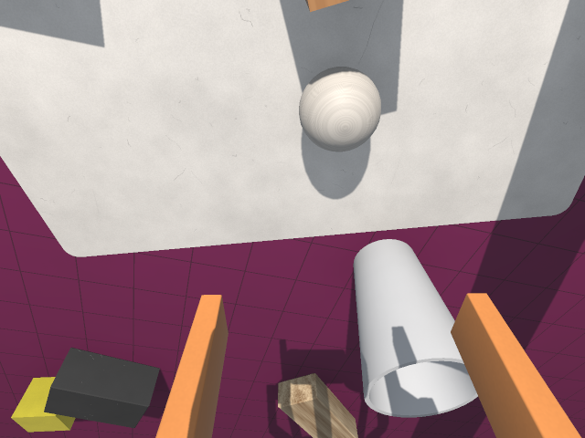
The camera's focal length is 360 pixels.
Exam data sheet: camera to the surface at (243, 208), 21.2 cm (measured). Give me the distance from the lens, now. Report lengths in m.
0.212m.
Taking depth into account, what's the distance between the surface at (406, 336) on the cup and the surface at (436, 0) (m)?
Approx. 0.148m.
